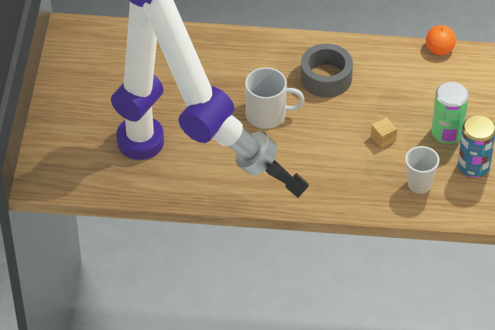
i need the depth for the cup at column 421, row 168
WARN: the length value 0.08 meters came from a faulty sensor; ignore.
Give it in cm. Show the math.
Real size ≈ 9.2 cm
Edges: (422, 146), (422, 193)
Size in the image = 193 - 146 = 47 px
Focal length ≈ 1900 px
Distance = focal length × real size / size in the image = 1900 × 9.2 / 47 = 371.9 cm
